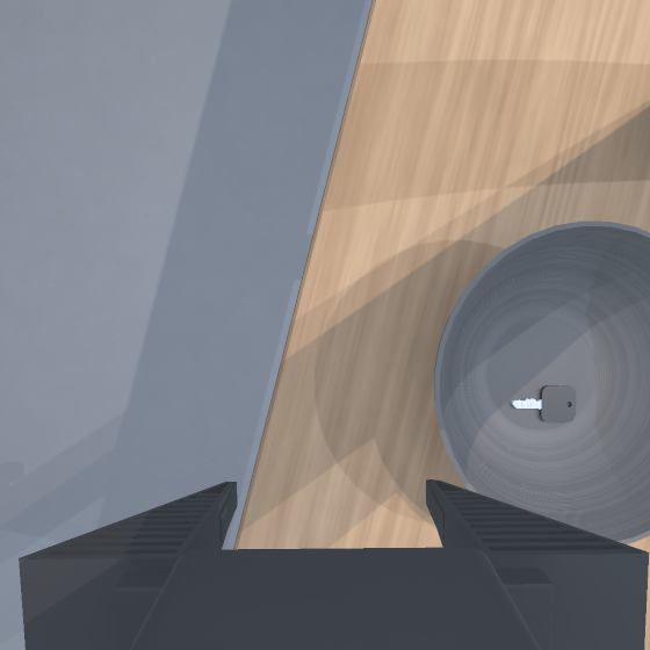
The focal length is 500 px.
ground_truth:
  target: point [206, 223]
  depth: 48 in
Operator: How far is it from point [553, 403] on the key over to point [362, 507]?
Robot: 6 in
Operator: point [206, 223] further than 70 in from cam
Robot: no
